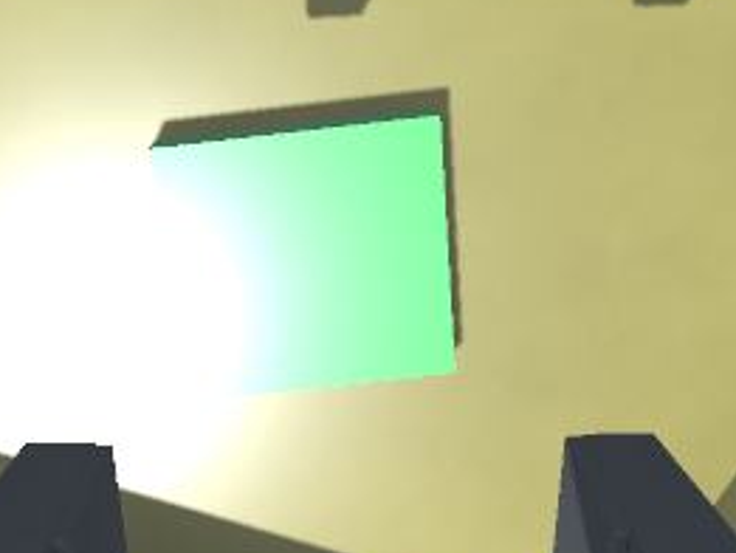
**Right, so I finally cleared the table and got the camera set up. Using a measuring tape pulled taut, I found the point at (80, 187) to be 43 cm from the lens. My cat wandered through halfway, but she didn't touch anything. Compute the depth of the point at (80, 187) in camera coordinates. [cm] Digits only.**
43

